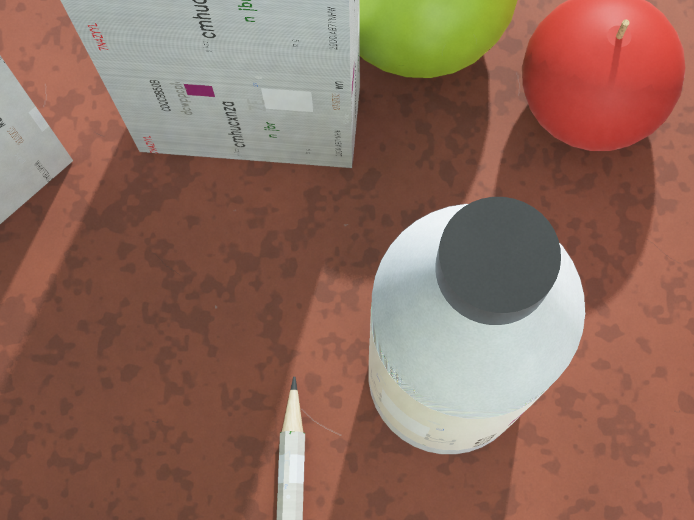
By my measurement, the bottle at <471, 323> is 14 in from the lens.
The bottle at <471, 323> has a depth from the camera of 14 in.
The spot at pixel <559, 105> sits 21 in from the camera.
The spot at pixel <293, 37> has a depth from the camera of 17 in.
